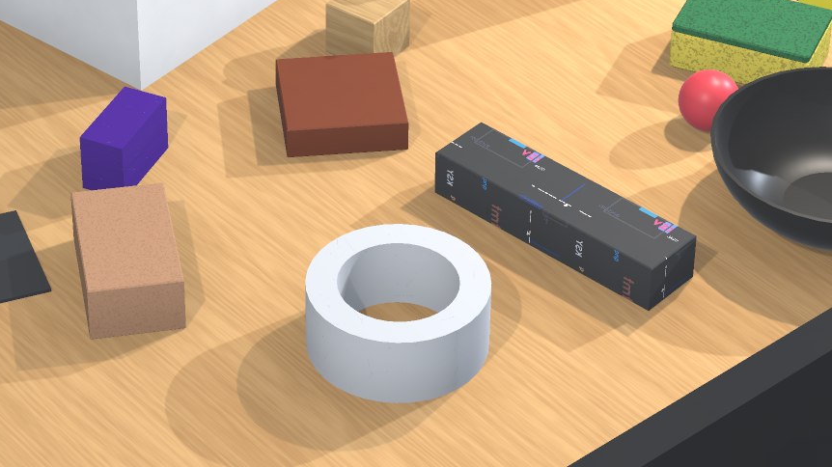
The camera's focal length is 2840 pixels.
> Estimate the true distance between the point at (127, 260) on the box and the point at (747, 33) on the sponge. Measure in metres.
0.49m
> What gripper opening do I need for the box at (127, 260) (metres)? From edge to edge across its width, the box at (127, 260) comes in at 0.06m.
0.06m
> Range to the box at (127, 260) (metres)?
1.72m
